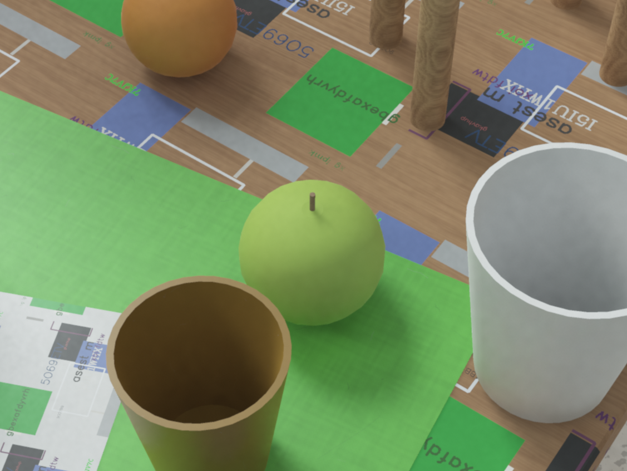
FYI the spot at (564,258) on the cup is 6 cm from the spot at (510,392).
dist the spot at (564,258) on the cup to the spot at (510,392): 6 cm.
